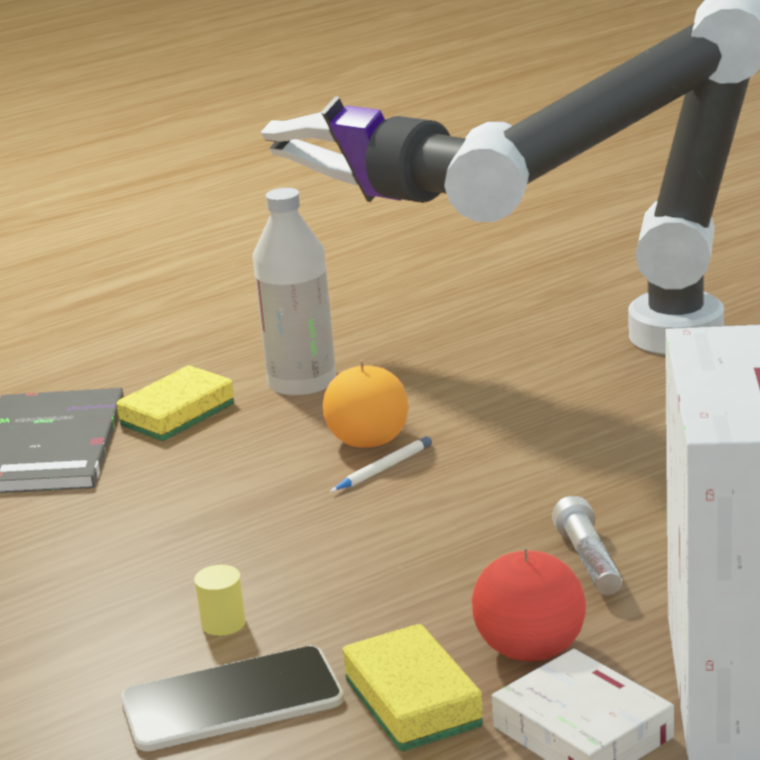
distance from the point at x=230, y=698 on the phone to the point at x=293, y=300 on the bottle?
496 millimeters

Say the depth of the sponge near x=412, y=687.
1139 millimeters

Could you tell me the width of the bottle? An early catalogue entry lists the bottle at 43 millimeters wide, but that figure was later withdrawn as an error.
66 millimeters

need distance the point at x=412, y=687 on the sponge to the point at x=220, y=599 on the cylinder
179 millimeters

